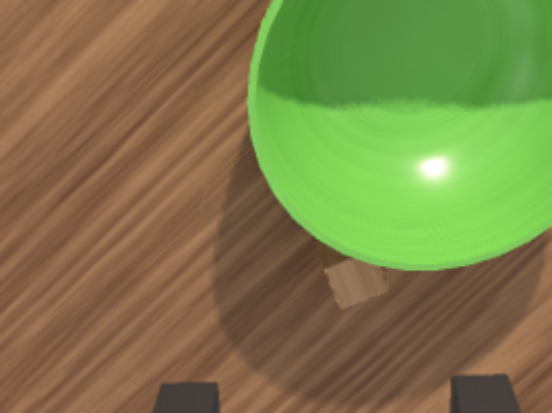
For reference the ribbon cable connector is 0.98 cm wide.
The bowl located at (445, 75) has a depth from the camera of 44 cm.
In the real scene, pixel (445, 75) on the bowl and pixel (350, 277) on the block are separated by 10 cm, point to point.
